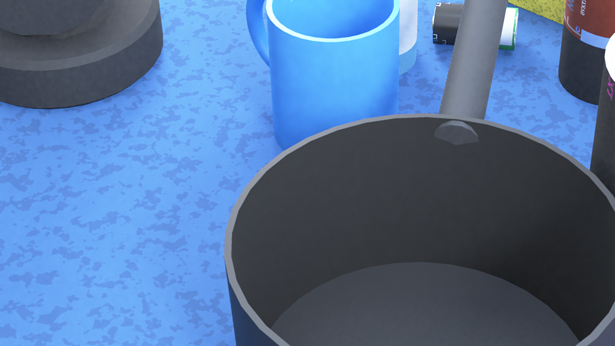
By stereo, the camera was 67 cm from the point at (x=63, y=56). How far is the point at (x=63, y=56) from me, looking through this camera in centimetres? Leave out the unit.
67
